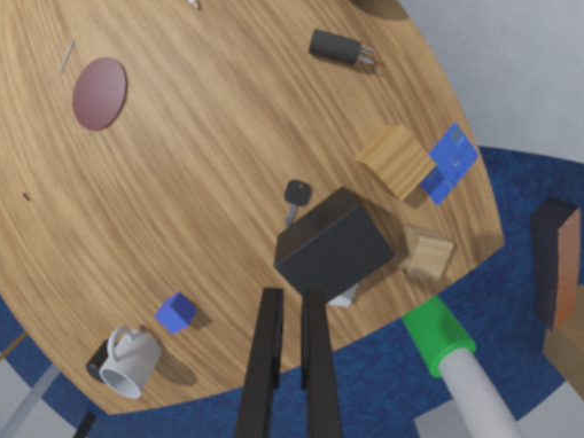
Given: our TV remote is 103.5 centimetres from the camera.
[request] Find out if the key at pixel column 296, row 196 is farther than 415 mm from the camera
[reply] No.
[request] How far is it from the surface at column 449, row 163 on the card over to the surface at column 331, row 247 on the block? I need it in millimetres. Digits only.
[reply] 180
